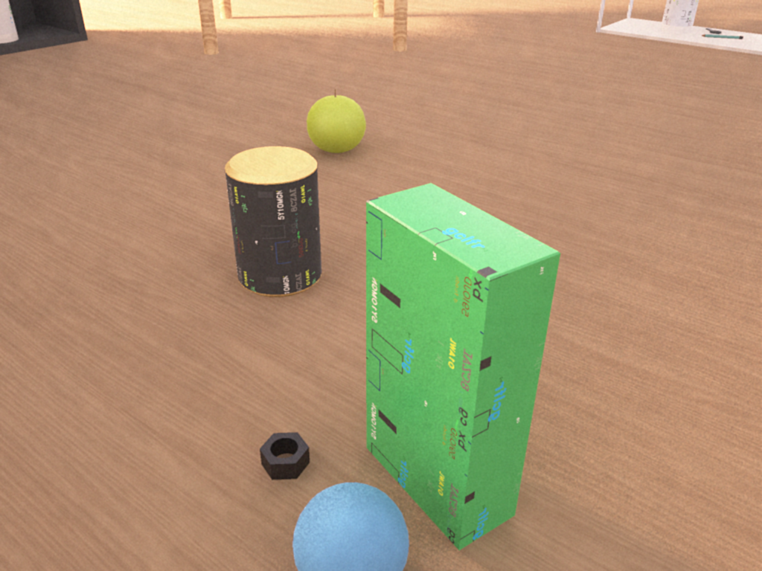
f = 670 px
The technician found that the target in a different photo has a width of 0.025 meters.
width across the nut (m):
0.028
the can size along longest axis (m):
0.126
